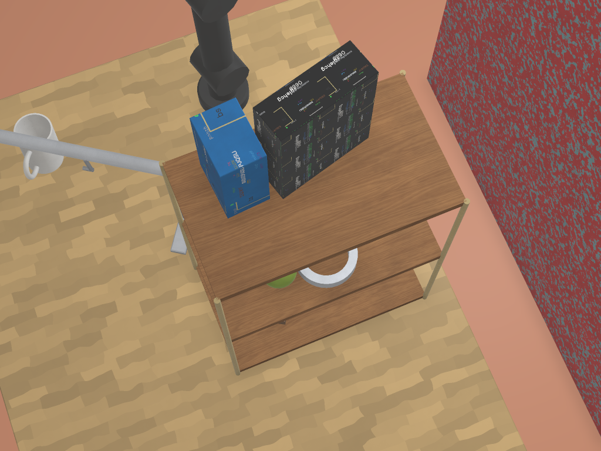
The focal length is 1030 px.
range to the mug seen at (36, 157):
1.9 meters
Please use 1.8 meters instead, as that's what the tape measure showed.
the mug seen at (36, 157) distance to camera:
1.8 meters
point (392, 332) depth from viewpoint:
1.9 meters
